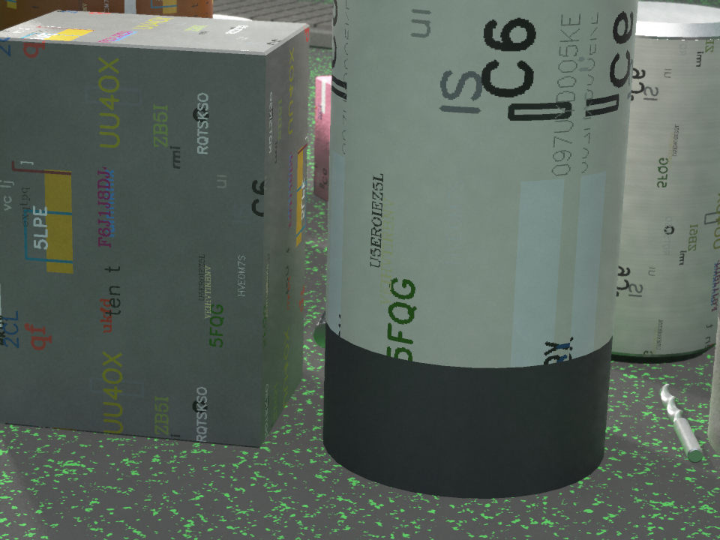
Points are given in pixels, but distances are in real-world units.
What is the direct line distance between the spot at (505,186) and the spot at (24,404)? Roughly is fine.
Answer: 17 cm.
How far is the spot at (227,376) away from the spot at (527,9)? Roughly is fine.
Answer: 15 cm.
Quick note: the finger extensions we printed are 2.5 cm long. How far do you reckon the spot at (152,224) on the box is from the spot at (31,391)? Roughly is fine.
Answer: 7 cm.
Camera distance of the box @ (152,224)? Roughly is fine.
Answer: 51 cm.
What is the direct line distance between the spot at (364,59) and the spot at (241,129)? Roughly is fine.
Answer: 5 cm.
